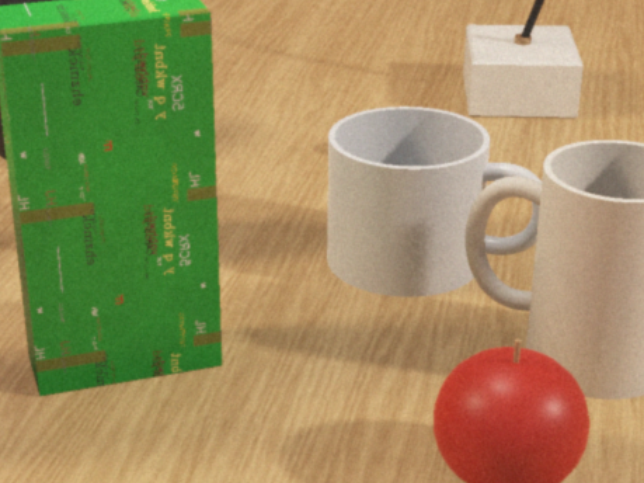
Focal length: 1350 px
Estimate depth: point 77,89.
Point 77,89 sits 0.578 meters from the camera.
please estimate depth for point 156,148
The camera depth at point 156,148 is 0.602 meters.
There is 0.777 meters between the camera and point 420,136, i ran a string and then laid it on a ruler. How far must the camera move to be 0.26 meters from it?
It works out to 0.517 meters.
